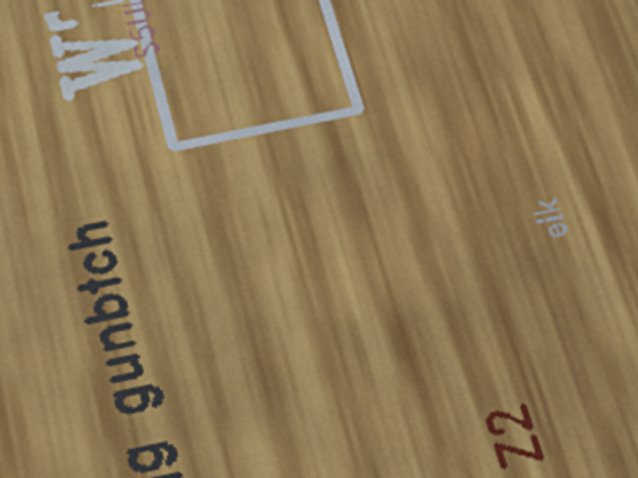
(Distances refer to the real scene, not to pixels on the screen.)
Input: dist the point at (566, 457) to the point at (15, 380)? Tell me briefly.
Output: About 15.3 centimeters.
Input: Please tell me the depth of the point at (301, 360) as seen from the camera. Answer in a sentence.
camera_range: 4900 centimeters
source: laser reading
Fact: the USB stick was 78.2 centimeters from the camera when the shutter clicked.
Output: That 4900 centimeters doesn't fit this picture. I'd estimate 77.6 centimeters.
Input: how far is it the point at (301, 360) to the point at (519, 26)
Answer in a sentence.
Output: It's about 13.8 centimeters.
